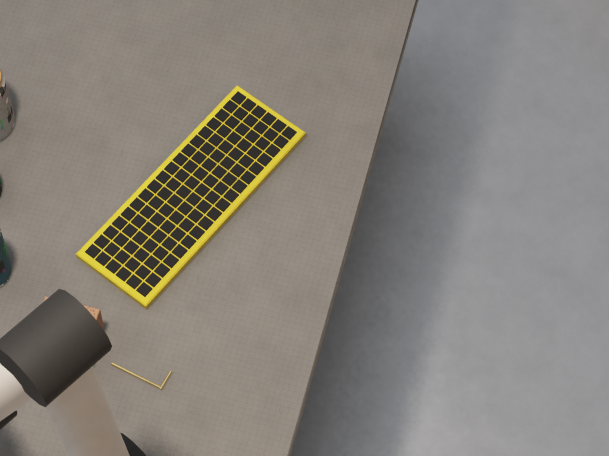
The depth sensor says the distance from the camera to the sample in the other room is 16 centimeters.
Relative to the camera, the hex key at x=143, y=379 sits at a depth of 232 centimeters.
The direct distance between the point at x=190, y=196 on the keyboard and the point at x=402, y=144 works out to 85 centimeters.
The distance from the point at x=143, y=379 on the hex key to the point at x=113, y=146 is 37 centimeters.
